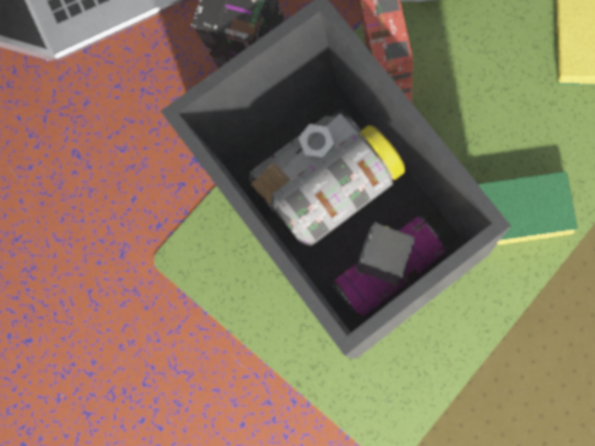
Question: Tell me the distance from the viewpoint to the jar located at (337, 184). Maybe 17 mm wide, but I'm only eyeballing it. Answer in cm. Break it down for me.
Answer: Physical size ≈ 6.2 cm
Edges: (319, 158), (356, 208)
Size in the image = √((356 - 319)² + (208 - 158)²) = 62 px
Focal length ≈ 850 px
Distance from the camera = focal length × physical size / size in the image = 850 × 6.2 / 62 = 85.0 cm
